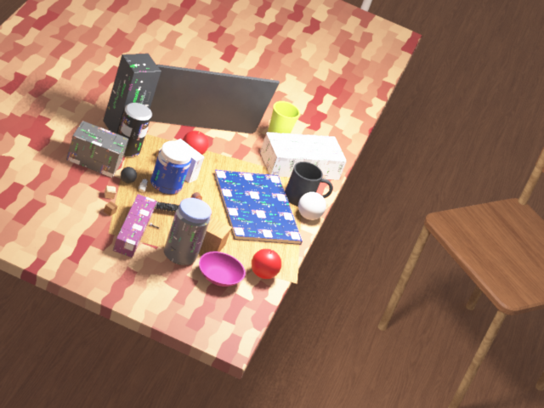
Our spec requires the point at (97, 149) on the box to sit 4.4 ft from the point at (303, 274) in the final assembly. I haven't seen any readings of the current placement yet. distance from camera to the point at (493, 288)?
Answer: 14.9 ft
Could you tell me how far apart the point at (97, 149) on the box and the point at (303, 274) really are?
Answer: 5.1 ft
